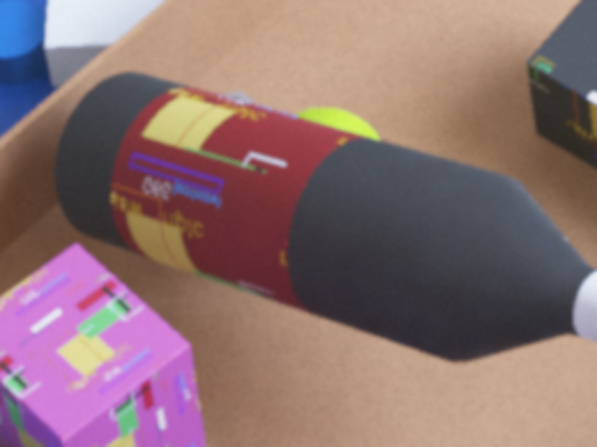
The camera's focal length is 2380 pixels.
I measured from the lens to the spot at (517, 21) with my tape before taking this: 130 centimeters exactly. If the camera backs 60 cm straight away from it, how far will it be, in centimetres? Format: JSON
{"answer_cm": 190}
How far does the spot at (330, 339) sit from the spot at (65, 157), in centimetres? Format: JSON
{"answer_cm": 15.8}
